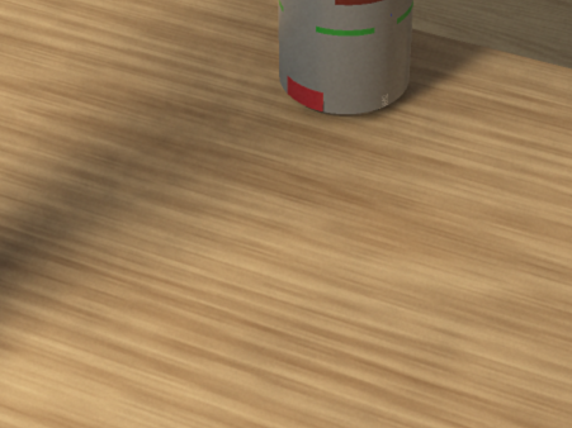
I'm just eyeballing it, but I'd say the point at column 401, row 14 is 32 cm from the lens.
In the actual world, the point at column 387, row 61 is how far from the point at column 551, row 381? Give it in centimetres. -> 20.3 cm
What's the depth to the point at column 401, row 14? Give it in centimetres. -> 76.7 cm
